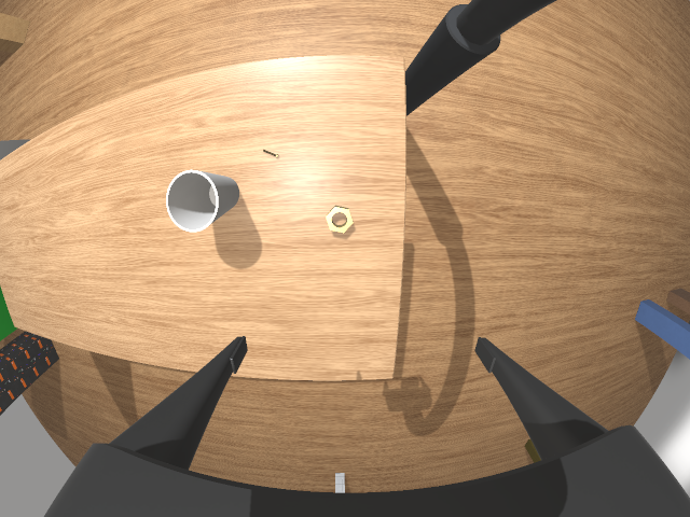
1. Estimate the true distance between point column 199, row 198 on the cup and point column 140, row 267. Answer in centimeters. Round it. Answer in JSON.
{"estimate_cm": 19}
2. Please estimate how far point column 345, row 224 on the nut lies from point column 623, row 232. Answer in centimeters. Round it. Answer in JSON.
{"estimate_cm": 197}
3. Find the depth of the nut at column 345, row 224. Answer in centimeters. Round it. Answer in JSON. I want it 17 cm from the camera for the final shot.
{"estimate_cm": 37}
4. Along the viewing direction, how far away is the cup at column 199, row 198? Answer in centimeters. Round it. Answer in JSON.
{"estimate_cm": 34}
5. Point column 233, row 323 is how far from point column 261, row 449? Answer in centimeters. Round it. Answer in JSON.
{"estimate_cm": 177}
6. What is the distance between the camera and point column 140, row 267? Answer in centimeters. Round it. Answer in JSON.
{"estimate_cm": 40}
